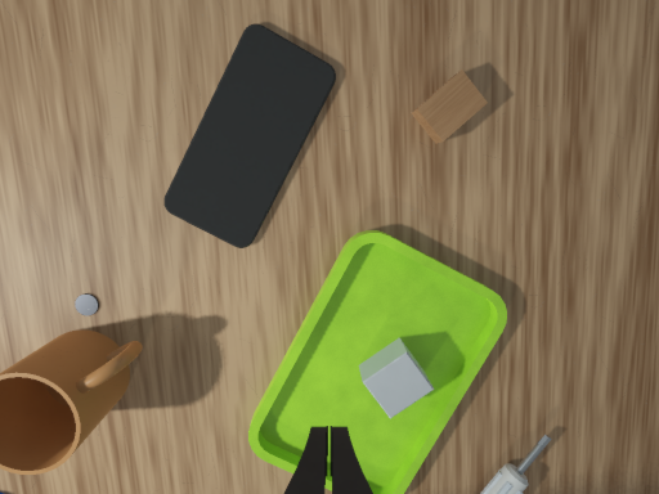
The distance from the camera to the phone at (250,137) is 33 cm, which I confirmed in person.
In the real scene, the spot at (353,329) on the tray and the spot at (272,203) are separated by 12 cm, point to point.
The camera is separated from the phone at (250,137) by 33 cm.
